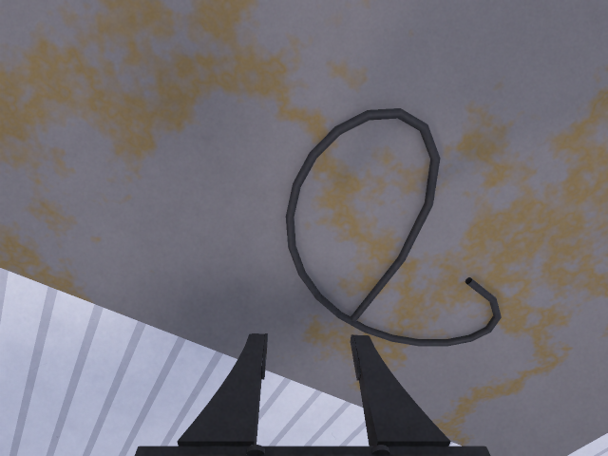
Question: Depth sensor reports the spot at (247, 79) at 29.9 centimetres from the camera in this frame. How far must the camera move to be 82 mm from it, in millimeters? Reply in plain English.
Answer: Going by the figure you gave, it's 217 mm.

